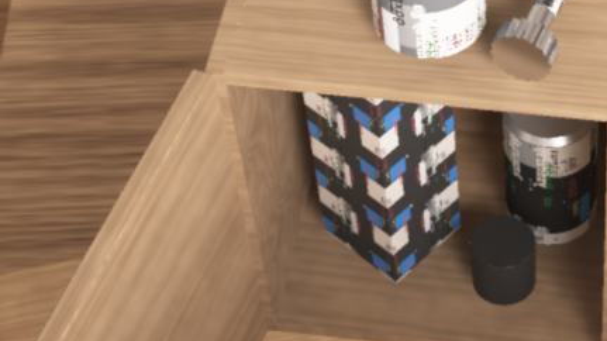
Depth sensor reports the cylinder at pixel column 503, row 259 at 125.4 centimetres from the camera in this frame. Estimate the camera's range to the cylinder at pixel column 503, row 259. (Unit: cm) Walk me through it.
Depth ≈ 125.4 cm (your figure)
No estimate is needed, so the answer is 125.4 cm.
